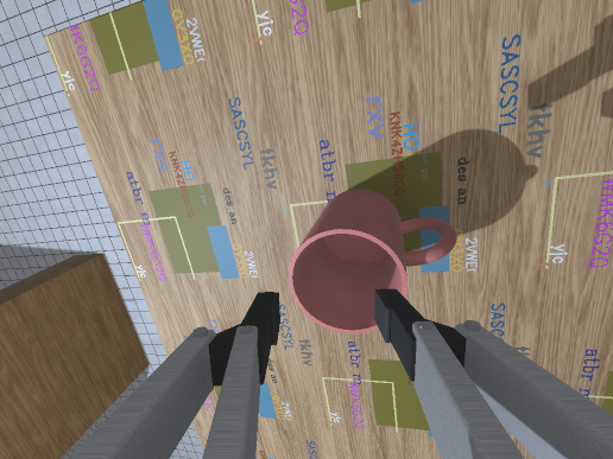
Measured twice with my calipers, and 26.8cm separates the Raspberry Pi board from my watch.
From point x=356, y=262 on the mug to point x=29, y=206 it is 157.7cm.
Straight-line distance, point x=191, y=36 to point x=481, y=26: 23.4cm.
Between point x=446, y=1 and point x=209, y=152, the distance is 23.1cm.
